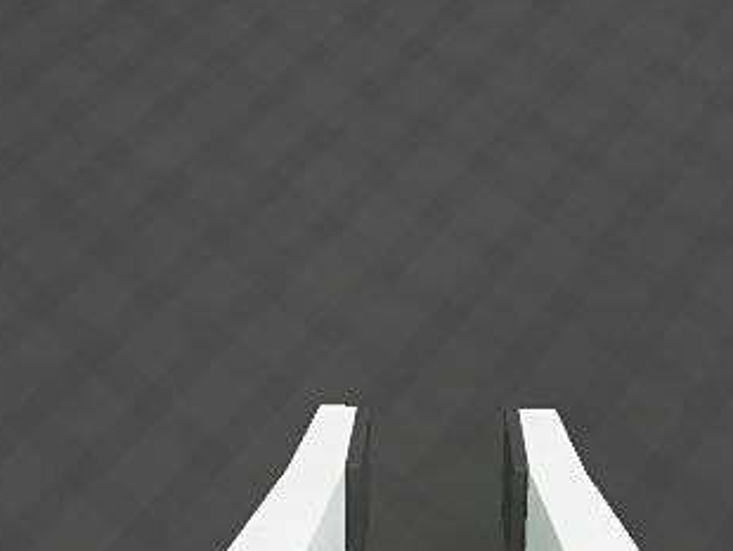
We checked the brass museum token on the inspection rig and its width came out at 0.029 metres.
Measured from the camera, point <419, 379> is 0.338 metres away.
